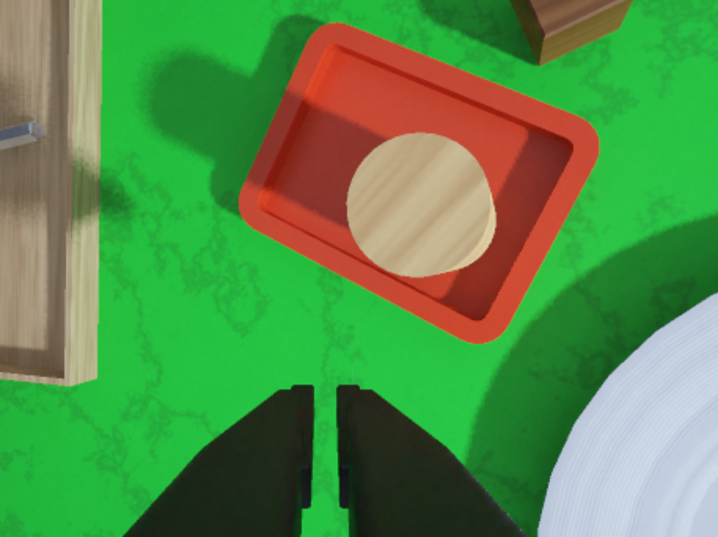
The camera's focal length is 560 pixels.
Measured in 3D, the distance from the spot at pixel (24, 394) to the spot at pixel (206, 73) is 17.6 cm.
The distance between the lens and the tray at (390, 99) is 21.3 cm.
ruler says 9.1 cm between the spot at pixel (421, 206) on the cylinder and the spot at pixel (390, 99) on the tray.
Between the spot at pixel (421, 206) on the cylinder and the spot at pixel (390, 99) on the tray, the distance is 9.1 cm.
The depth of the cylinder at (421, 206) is 15.7 cm.
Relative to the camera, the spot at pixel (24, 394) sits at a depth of 28.7 cm.
